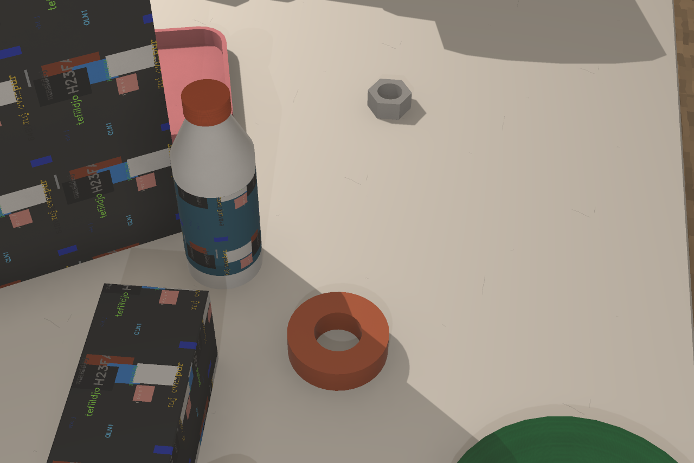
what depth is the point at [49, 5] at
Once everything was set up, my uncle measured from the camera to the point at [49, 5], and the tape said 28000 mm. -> 28000 mm can't be right. It looks like about 565 mm.
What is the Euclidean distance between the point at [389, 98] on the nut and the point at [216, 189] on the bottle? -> 263 mm
